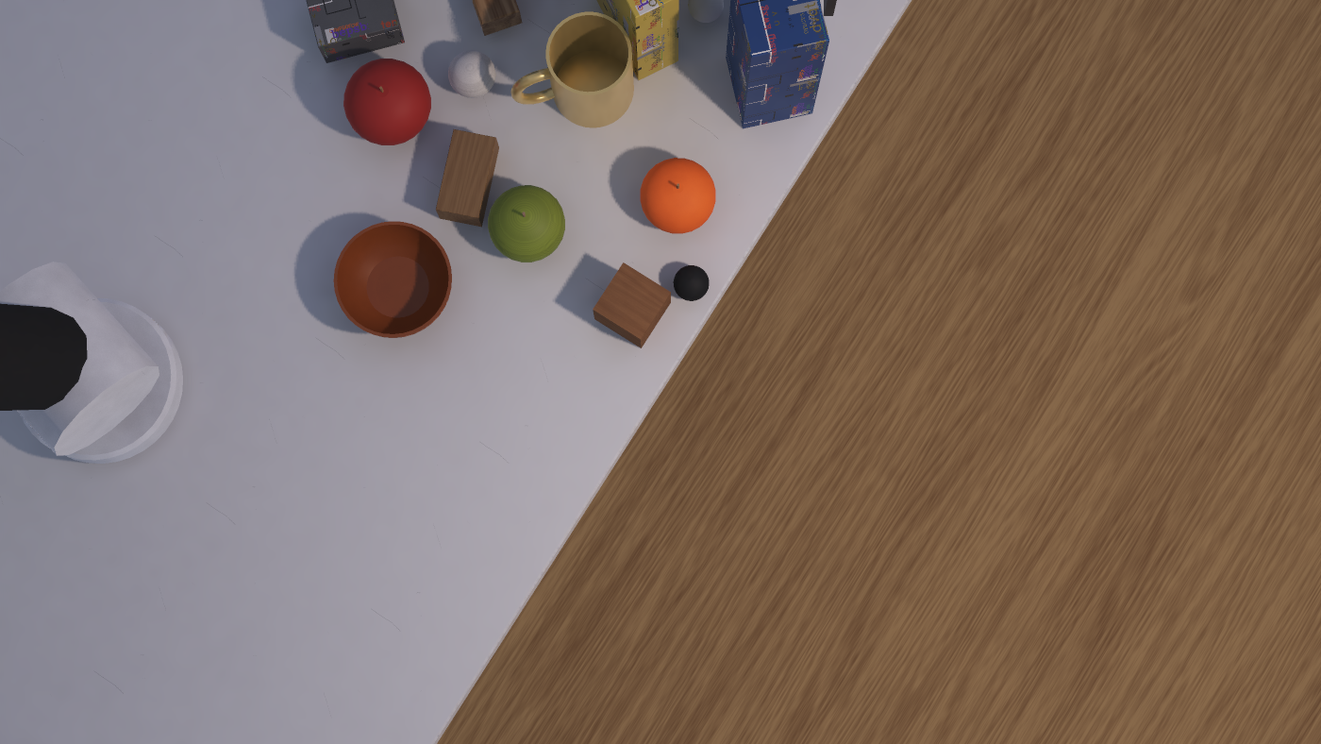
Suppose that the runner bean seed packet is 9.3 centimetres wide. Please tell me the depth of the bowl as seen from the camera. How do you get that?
Physical size: about 10.3 cm
Opposite edges: (334, 279), (451, 279)
Size in the image = 451 - 334 = 117 px
Focal length: about 2240 px
Depth = focal length * physical size / size in the image = 2240 * 10.3 / 117 = 197.2 cm
